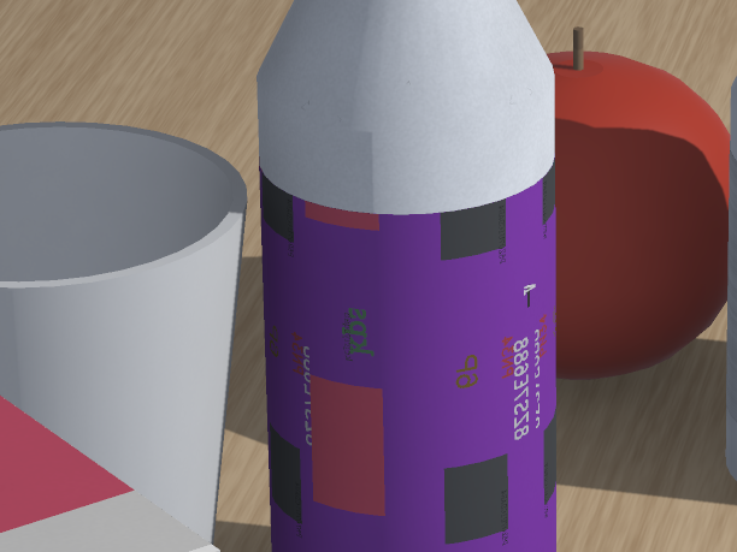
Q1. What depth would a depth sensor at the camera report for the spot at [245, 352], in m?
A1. about 1.103 meters

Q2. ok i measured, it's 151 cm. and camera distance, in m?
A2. 1.51 meters

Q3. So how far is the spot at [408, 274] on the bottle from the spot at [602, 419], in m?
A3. about 0.222 meters

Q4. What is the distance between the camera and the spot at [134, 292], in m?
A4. about 1.221 meters

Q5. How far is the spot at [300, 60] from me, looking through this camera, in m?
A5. about 1.248 meters

